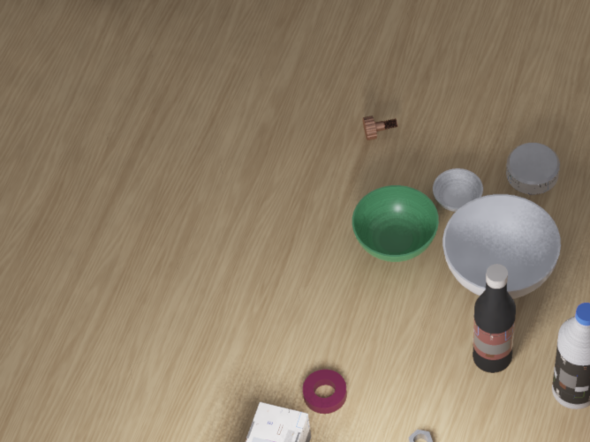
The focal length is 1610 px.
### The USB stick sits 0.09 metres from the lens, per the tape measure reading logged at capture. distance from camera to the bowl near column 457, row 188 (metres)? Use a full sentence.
The distance from the camera to the bowl near column 457, row 188 is 2.59 metres.

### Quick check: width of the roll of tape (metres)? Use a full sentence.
The physical width of the roll of tape comes out to 0.06 metres.

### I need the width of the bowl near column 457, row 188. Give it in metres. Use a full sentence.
The span of the bowl near column 457, row 188 from edge to edge is 0.07 metres.

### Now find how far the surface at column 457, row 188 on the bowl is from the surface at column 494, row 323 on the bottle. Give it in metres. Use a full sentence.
The surface at column 494, row 323 on the bottle and the surface at column 457, row 188 on the bowl are 0.37 metres apart.

